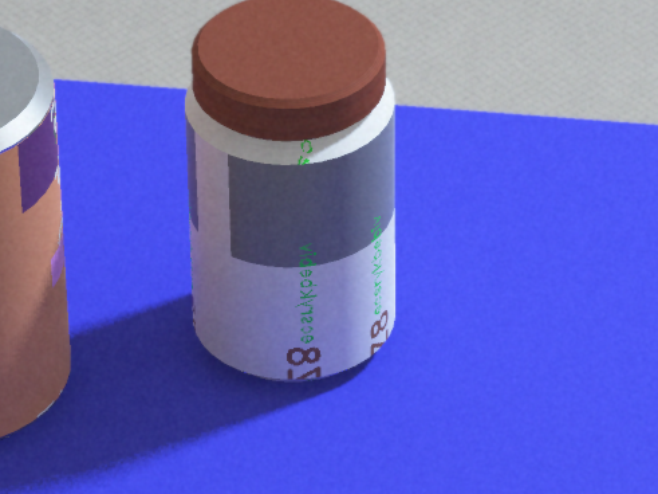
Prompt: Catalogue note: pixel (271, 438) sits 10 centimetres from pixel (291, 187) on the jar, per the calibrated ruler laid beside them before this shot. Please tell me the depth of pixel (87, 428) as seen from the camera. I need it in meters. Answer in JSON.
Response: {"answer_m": 1.64}

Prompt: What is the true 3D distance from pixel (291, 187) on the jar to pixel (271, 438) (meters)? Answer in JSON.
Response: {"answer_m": 0.1}

